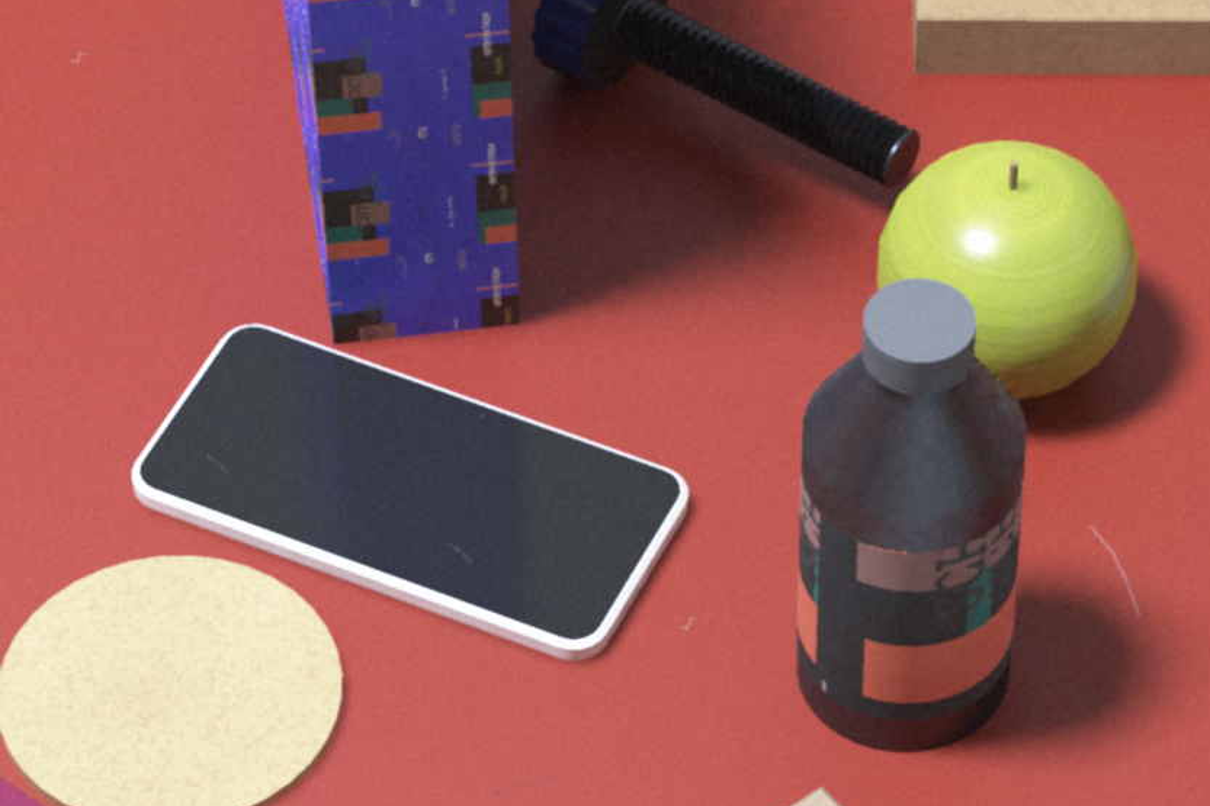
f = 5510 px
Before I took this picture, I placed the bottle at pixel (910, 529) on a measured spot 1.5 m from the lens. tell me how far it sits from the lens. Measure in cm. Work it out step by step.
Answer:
Distance from the camera = 150.0 cm (from the question)
So the depth is 150.0 cm.
